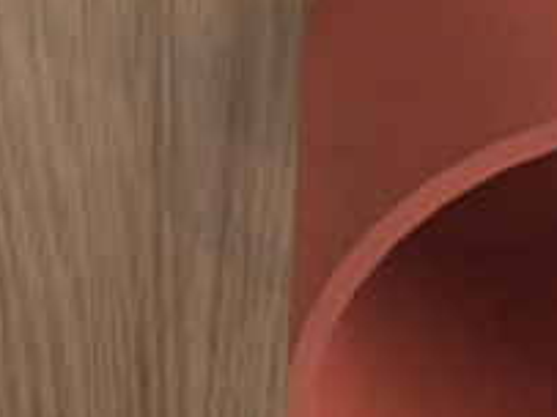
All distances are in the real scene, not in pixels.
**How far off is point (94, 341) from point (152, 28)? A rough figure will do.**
3 in

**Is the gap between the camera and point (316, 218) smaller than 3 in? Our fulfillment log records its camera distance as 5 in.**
No

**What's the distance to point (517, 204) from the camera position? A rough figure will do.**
9 in

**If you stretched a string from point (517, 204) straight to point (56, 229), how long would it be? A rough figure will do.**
4 in

